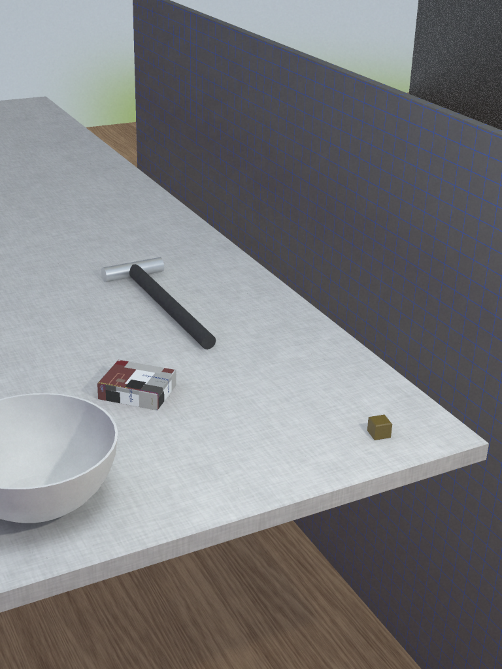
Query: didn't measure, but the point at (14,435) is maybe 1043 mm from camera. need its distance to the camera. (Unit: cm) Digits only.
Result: 121.2
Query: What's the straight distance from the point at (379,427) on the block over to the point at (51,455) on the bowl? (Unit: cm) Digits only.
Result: 42.6
